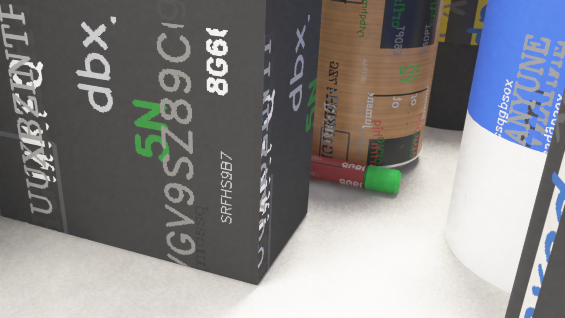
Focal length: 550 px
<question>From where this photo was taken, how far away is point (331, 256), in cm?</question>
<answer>15.6 centimeters</answer>
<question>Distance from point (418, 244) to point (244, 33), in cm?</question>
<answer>8.5 centimeters</answer>
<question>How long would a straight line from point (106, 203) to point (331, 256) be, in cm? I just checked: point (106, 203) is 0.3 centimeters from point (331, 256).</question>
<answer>Roughly 6.4 centimeters. The 0.3 centimeters figure must have the wrong number or unit.</answer>
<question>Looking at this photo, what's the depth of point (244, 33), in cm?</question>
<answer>11.7 centimeters</answer>
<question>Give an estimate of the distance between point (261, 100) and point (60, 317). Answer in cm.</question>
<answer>6.9 centimeters</answer>
